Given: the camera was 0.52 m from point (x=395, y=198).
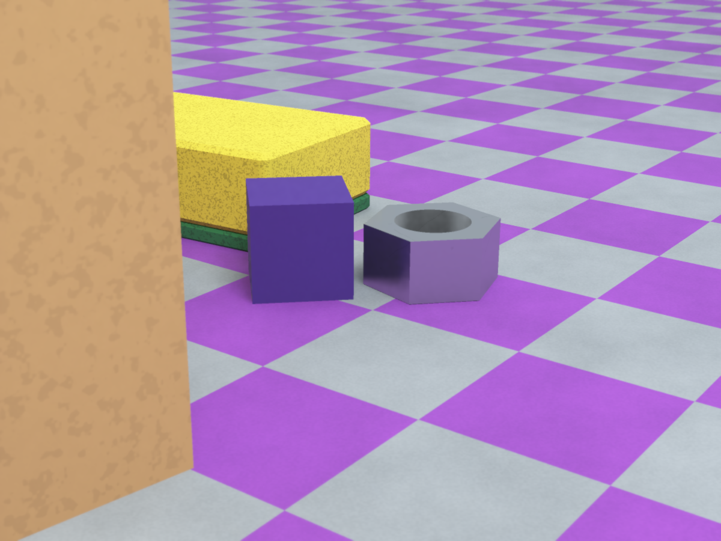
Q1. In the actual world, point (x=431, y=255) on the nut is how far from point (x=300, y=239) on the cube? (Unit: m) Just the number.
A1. 0.047

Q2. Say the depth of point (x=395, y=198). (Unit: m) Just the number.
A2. 0.52

